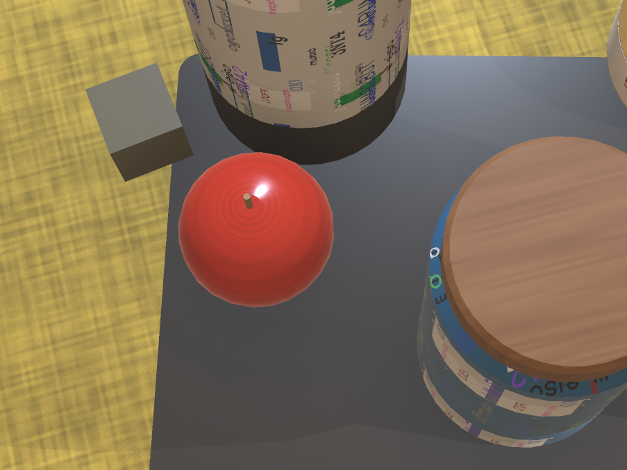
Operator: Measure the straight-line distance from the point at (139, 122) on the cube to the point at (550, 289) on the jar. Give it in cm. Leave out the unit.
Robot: 20.7
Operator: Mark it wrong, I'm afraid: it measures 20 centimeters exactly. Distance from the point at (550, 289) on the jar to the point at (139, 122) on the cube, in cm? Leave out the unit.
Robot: 20
